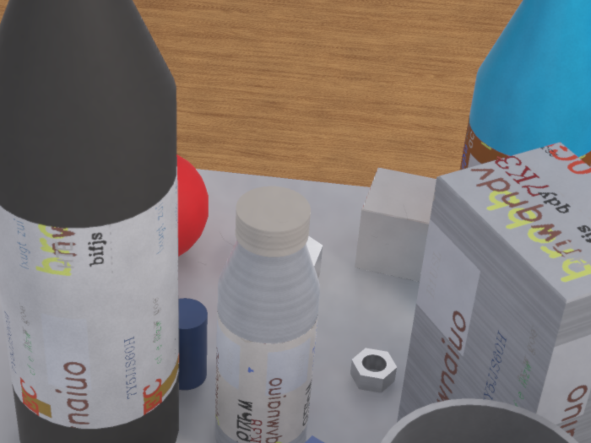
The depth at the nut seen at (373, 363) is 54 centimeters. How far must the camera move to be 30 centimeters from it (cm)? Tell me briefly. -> That would be 24 centimeters.
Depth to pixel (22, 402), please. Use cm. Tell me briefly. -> Pixel (22, 402) has a depth from the camera of 46.5 centimeters.
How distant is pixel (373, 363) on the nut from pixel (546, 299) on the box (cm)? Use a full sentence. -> The vector from pixel (546, 299) on the box to pixel (373, 363) on the nut has a length of 15.8 centimeters.
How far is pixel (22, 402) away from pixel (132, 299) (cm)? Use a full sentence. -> Measured point to point, pixel (22, 402) and pixel (132, 299) are 7.8 centimeters apart.
